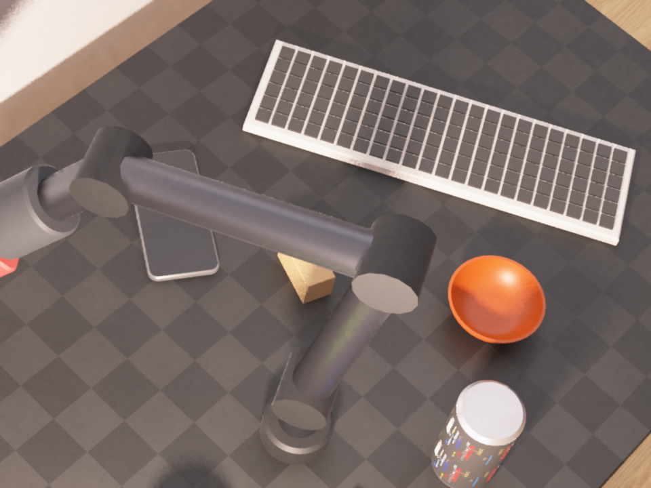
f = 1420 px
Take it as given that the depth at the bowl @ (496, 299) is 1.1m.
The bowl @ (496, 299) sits 1.1m from the camera.
